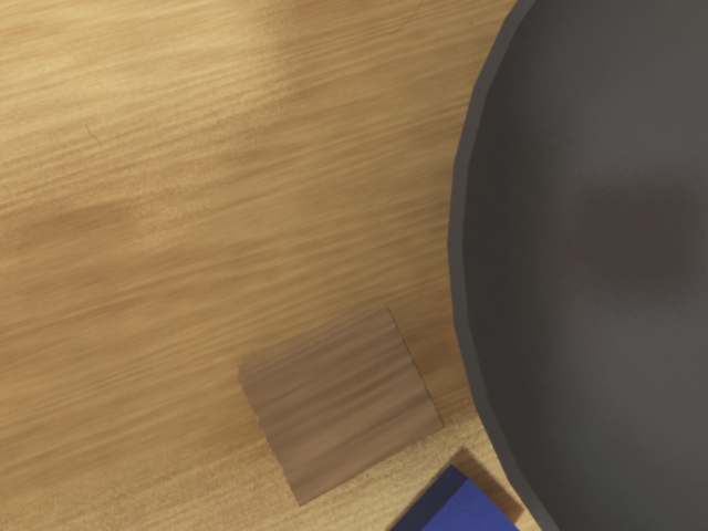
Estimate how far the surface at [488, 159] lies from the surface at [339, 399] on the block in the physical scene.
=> 6 cm
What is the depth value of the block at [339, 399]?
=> 13.1 cm
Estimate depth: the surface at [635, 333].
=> 16.8 cm
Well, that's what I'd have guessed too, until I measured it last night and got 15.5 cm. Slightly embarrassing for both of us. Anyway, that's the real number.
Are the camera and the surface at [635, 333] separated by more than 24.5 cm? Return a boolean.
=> false
